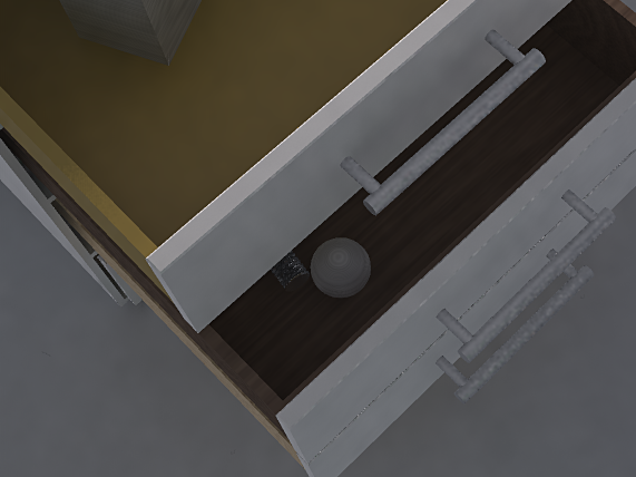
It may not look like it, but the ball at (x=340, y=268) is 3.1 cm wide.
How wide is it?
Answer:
3.1 cm
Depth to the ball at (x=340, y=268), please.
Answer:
around 61.2 cm
